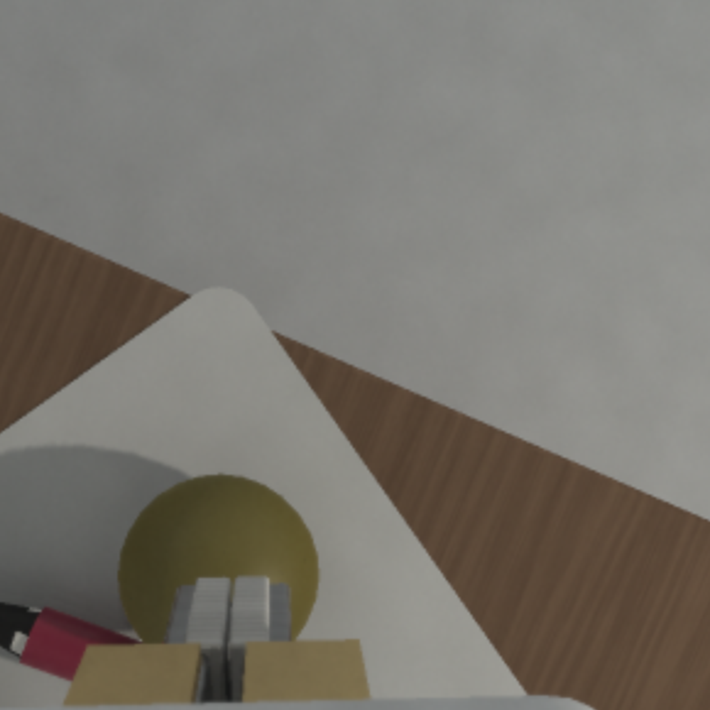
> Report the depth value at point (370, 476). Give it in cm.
around 24.1 cm
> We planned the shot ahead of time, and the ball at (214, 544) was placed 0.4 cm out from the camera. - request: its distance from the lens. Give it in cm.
About 17.8 cm, going by the photo. Is 0.4 cm a typo?
